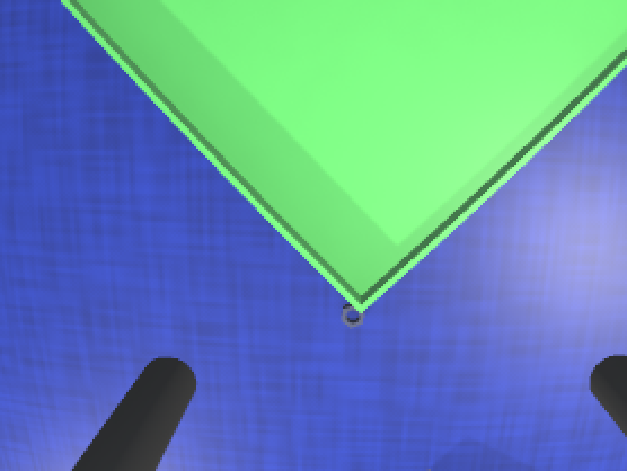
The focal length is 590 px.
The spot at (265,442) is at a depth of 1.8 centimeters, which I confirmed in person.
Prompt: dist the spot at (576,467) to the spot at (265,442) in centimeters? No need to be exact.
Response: 17 centimeters

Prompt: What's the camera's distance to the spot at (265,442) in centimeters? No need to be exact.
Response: That 1.8 centimeters doesn't fit this picture. I'd estimate 29 centimeters.

